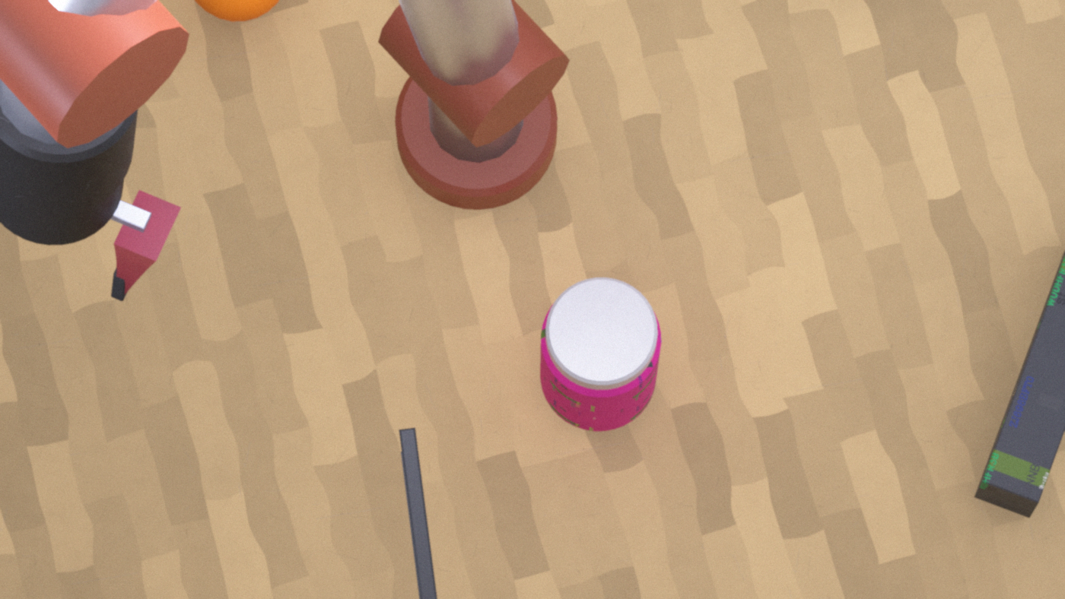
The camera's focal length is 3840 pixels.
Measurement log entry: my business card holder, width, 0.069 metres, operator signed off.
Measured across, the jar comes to 0.07 metres.
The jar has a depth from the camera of 2.24 metres.
